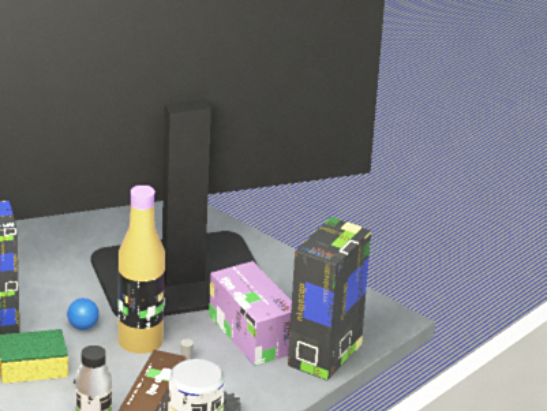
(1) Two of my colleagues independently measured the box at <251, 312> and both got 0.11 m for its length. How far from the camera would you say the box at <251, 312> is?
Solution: 2.21 m
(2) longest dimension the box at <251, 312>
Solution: 0.11 m
